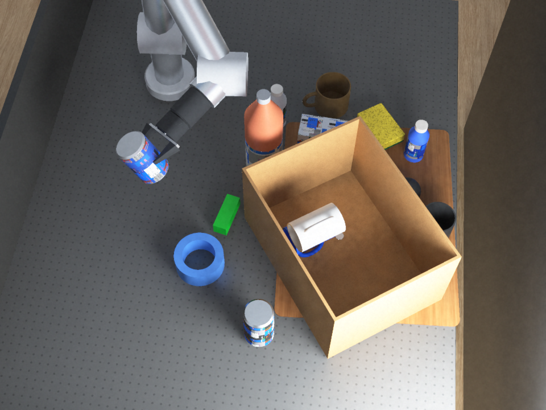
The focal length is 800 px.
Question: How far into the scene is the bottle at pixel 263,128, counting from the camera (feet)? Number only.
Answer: 5.8

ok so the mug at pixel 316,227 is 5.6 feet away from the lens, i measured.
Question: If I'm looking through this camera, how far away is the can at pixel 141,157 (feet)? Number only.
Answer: 5.7

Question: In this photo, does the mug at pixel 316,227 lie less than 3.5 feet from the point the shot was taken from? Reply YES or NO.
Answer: NO

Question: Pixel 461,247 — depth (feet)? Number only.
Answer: 8.5

